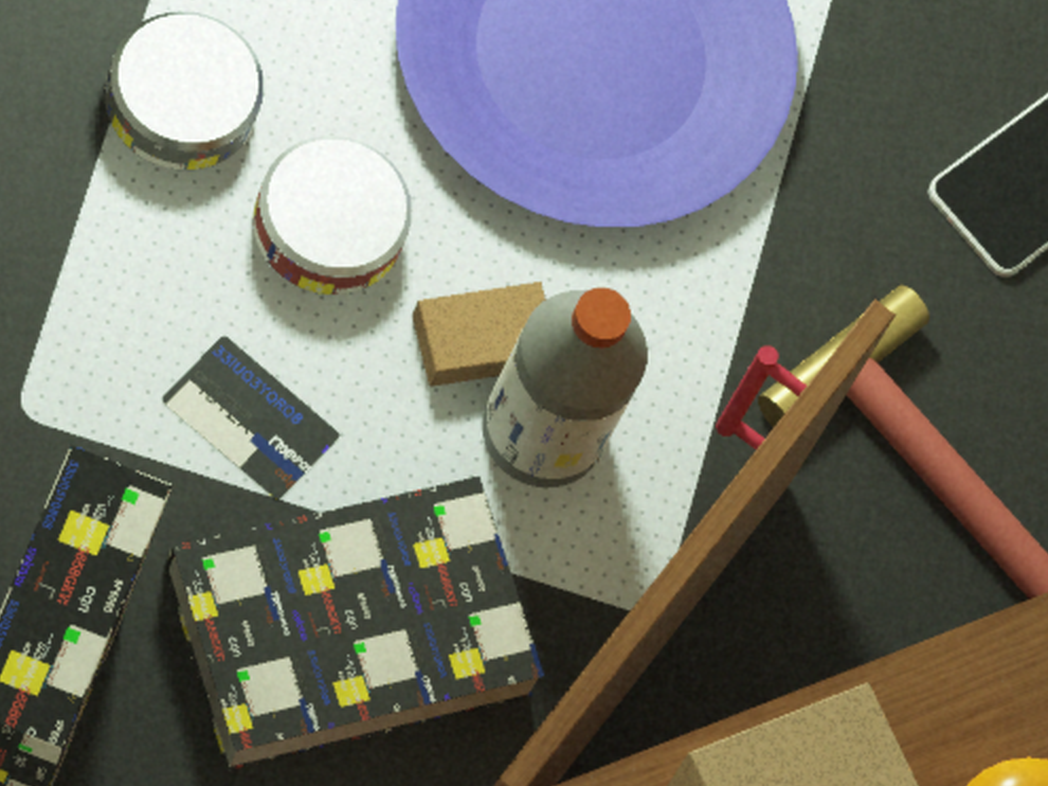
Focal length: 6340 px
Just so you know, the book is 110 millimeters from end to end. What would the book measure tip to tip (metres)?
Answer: 0.11 m
